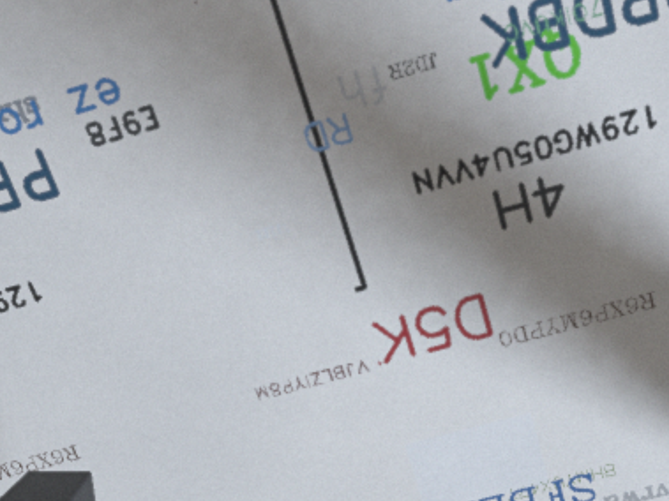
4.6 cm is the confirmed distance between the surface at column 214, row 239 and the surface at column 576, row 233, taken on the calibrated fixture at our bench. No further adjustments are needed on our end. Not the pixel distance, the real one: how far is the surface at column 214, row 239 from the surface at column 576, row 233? It's 4.6 cm.
